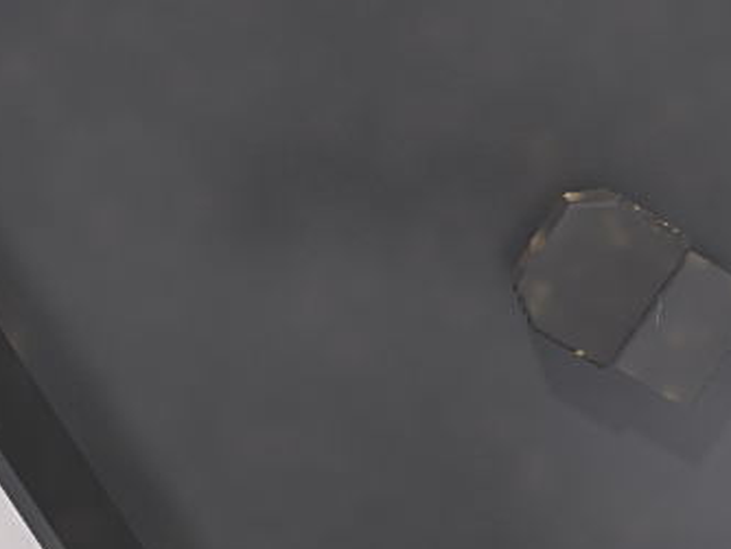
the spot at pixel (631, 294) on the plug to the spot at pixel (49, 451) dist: 107 millimetres
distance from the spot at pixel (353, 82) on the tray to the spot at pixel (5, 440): 86 millimetres
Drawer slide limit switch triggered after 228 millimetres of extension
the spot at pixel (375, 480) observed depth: 184 millimetres
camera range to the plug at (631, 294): 161 millimetres
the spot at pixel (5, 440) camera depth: 161 millimetres
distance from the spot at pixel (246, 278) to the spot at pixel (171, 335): 18 millimetres
